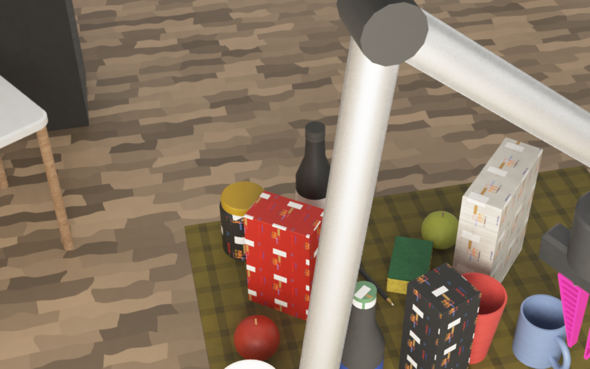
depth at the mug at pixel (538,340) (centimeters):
122.4
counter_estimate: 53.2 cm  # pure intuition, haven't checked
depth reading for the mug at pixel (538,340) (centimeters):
122.4
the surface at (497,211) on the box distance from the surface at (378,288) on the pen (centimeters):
24.7
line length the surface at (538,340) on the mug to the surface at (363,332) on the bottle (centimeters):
28.9
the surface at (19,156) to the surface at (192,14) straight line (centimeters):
105
